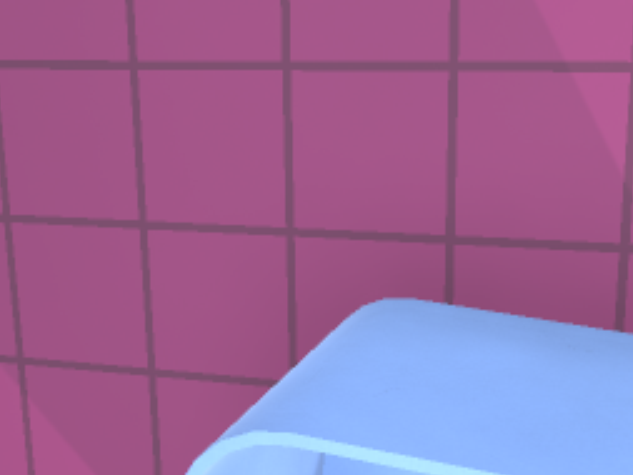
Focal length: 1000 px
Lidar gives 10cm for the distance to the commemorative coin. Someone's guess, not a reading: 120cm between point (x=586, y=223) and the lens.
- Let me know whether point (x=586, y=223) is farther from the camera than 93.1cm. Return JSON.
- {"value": false}
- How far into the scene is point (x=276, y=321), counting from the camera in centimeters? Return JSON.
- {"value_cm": 25.3}
